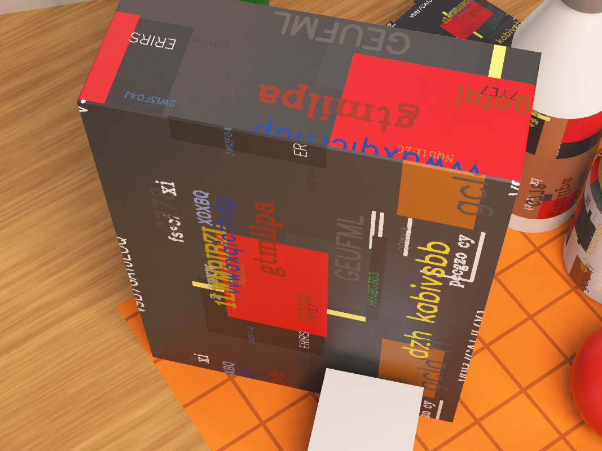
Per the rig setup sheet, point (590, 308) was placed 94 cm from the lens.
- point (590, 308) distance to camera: 94 cm.
